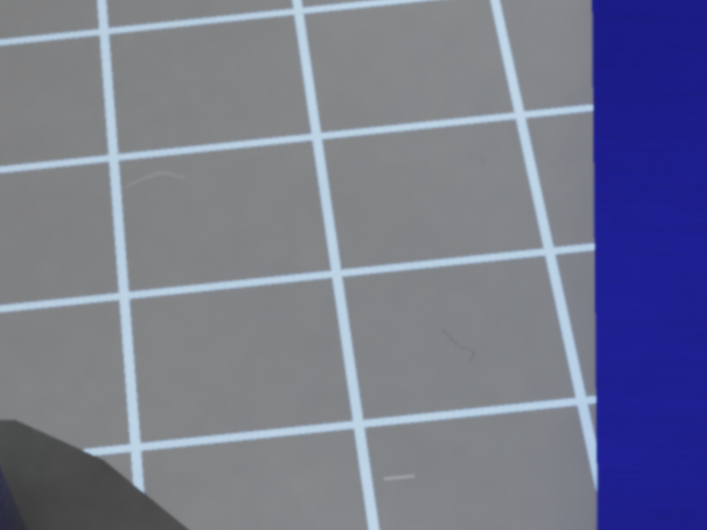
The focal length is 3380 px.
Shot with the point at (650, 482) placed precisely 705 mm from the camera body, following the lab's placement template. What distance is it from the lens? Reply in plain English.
It's 705 mm.
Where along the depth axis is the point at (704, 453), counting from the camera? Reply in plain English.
The depth is 695 mm.
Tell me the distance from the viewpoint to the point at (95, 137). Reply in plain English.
Depth: 880 mm.
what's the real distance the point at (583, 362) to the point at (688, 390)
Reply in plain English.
It comes to 132 mm.
